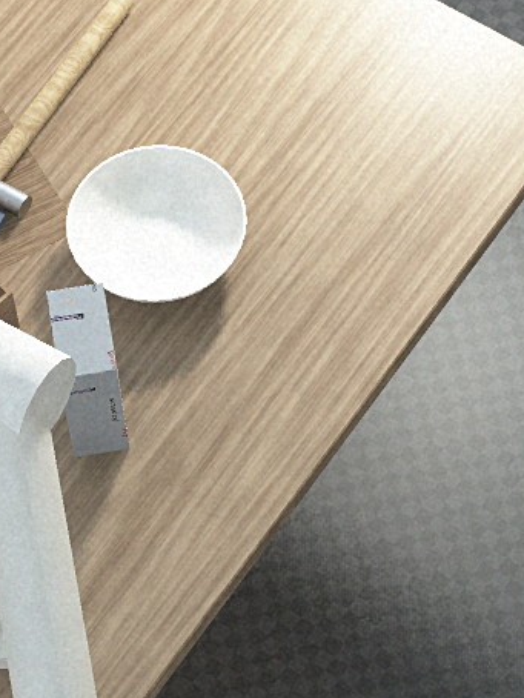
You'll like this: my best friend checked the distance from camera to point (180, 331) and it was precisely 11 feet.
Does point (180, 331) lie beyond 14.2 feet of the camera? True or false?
false
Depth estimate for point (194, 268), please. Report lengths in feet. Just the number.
11.1
